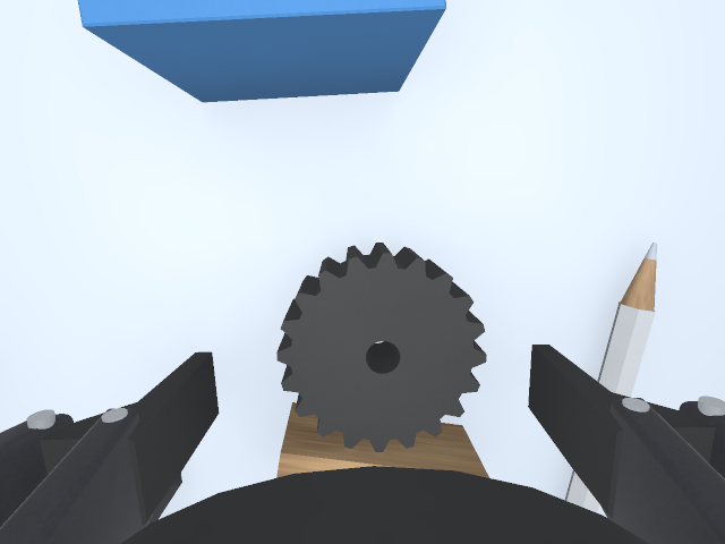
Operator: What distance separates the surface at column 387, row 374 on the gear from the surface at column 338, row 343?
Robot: Approximately 1.6 cm.
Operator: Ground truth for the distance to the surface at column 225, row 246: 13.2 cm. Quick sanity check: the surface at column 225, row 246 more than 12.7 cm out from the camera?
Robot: Yes.
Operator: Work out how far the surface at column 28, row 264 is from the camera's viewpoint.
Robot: Approximately 13 cm.
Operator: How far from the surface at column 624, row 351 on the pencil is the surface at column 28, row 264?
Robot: Approximately 19.2 cm.
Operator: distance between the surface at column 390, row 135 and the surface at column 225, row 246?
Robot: Approximately 6.2 cm.
